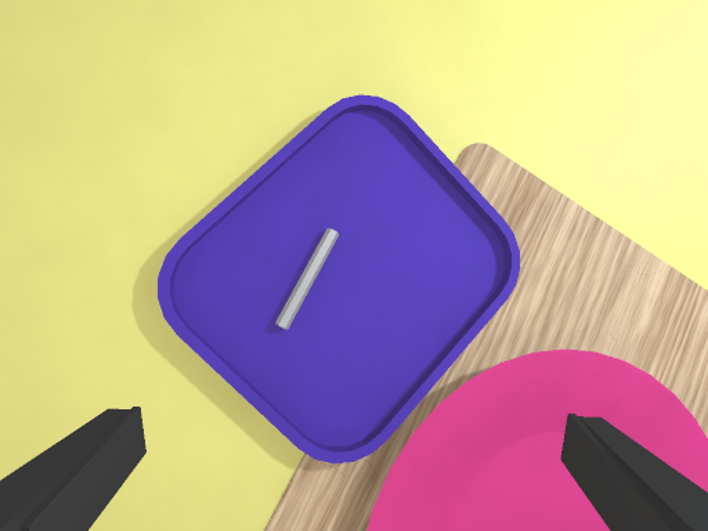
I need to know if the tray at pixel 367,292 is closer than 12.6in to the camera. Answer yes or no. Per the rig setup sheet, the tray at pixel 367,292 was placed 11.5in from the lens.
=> Yes.
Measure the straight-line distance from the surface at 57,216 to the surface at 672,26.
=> 22in.
